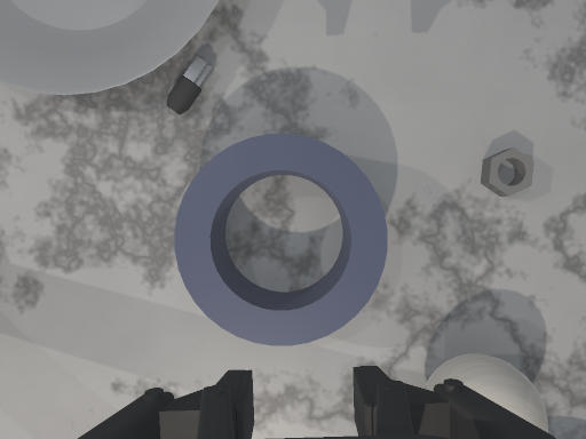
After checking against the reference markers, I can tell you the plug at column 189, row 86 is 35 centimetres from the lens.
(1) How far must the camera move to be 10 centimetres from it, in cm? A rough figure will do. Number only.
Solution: 25
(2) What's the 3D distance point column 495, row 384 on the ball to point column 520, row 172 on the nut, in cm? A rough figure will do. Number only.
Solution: 17
